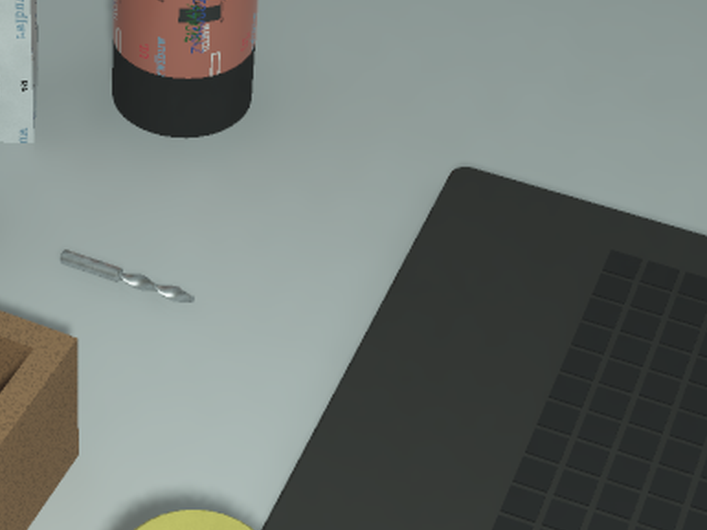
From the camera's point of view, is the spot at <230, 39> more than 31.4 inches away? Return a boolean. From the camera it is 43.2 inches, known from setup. true
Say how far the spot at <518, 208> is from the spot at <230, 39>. 6.7 inches
